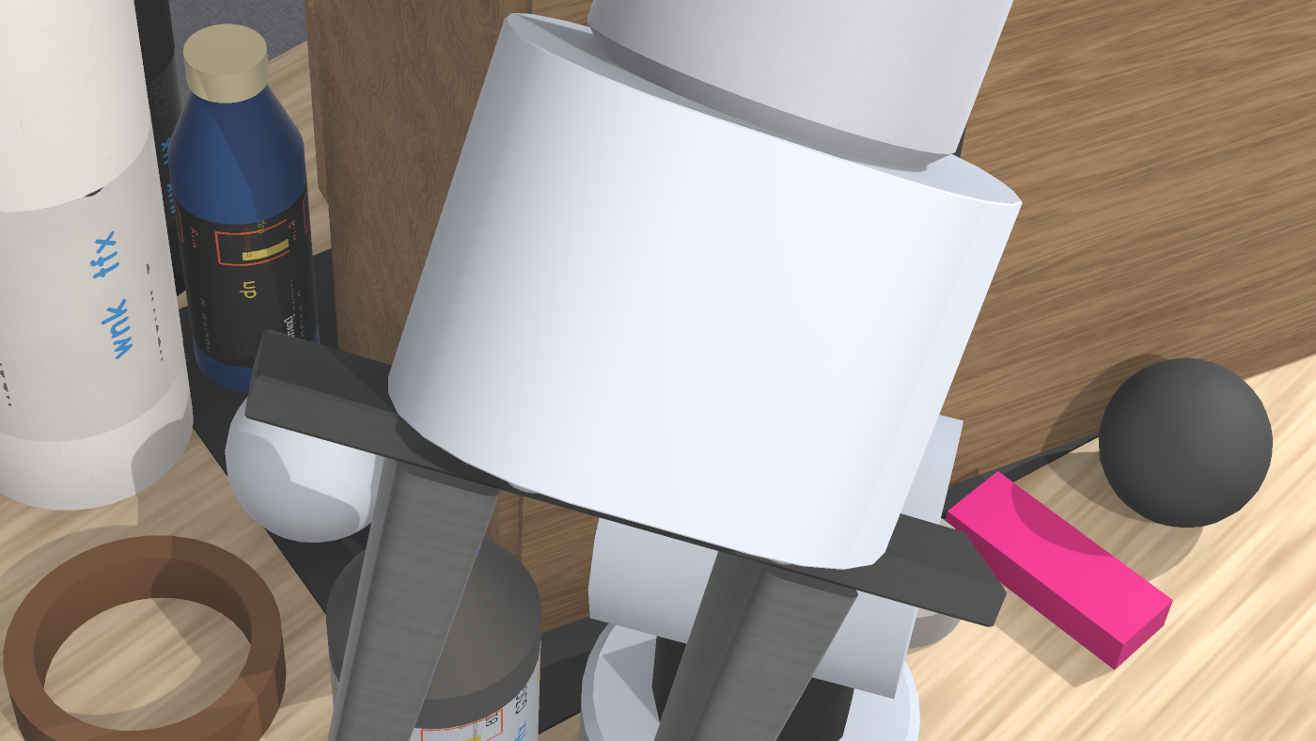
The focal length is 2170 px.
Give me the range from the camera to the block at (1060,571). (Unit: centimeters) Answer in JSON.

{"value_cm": 82.9}

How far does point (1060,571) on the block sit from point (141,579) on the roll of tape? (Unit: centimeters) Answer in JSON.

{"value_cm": 34.6}

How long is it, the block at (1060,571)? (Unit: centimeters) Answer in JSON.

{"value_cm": 8.9}

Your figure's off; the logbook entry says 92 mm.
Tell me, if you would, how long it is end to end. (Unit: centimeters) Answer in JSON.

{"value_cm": 9.2}

